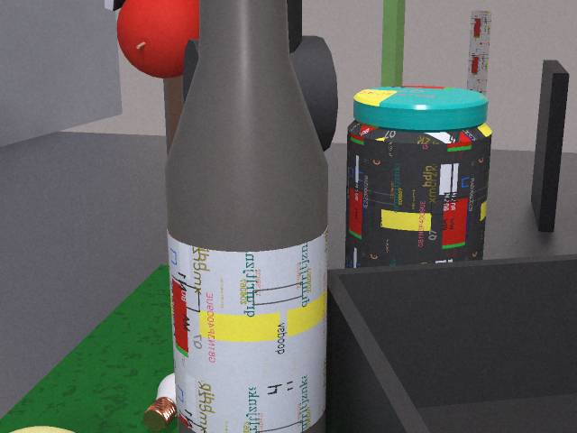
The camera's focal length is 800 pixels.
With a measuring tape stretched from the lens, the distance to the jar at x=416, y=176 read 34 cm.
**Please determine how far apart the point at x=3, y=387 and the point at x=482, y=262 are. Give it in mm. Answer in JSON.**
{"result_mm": 1515}

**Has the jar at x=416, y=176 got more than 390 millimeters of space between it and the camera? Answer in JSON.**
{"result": false}

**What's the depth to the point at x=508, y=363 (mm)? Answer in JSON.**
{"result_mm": 302}

